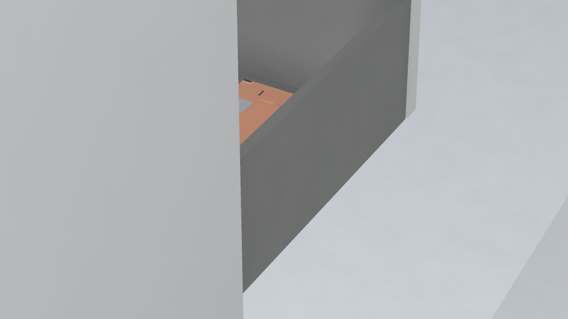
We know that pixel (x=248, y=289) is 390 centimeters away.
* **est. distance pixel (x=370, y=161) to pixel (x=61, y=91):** 330 centimeters
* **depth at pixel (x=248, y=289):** 390 centimeters
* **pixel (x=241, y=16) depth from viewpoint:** 164 centimeters
